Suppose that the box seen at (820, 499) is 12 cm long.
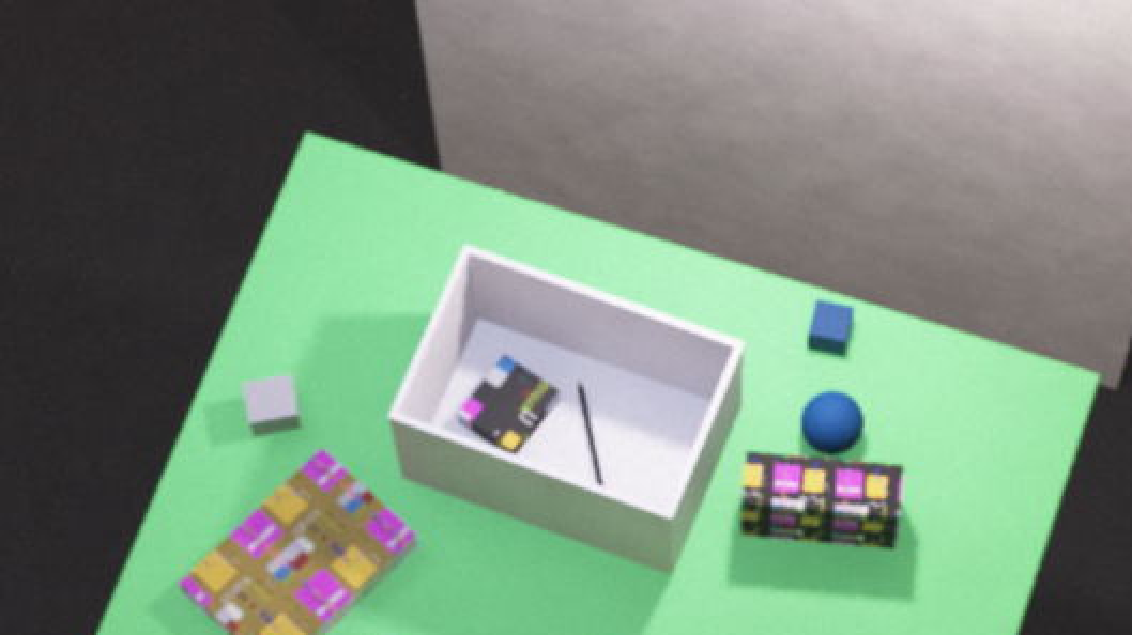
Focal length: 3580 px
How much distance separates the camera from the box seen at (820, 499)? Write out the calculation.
True span = 12.0 cm (from the question)
Edges: (744, 493), (899, 507)
Span in pixels = √((899 − 744)² + (507 − 493)²) = 156 px
Depth = focal length × true span ÷ span in pixels = 3580 × 12.0 ÷ 156 = 275.4 cm
